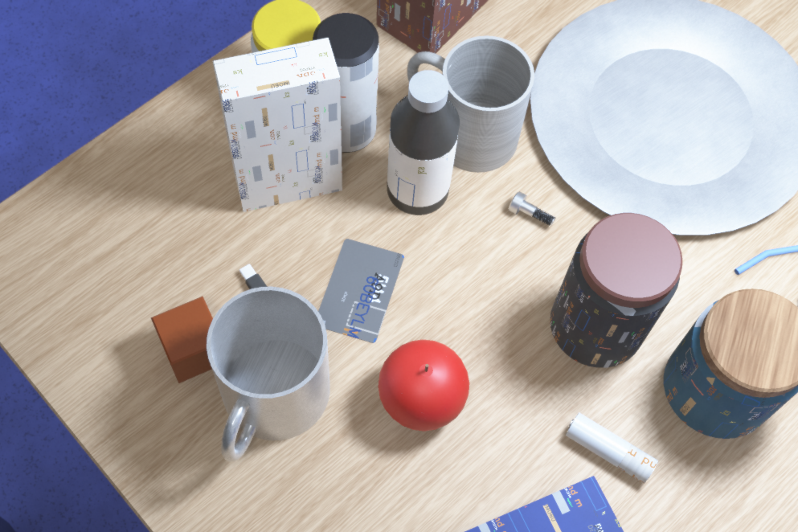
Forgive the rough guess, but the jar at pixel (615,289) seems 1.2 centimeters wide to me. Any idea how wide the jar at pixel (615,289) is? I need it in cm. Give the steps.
Depth ≈ 78.2 cm
Edge pixels: (569, 267), (661, 313)
Apparent size = √((661 - 569)² + (313 - 267)²) = 103 px
Focal length ≈ 1070 px
Real size = depth × apparent size / focal length = 78.2 × 103 / 1070 = 7.5 cm
